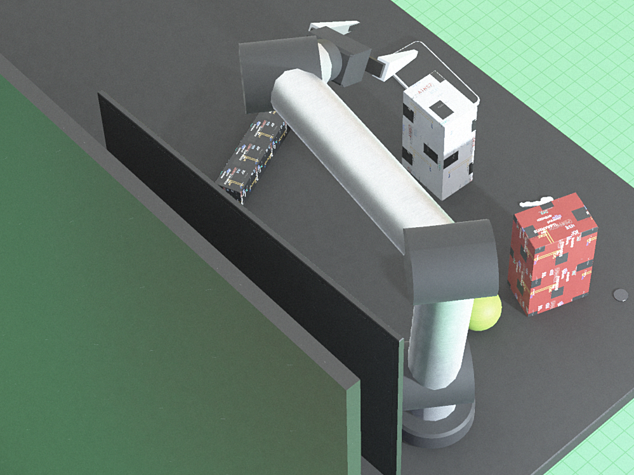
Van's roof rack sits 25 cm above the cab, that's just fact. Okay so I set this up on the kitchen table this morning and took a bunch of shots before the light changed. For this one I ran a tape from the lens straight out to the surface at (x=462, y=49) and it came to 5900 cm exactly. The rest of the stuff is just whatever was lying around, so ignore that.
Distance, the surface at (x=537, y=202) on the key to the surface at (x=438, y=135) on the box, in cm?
21 cm
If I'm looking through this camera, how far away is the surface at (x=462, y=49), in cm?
Roughly 441 cm. The 5900 cm figure must have the wrong number or unit.
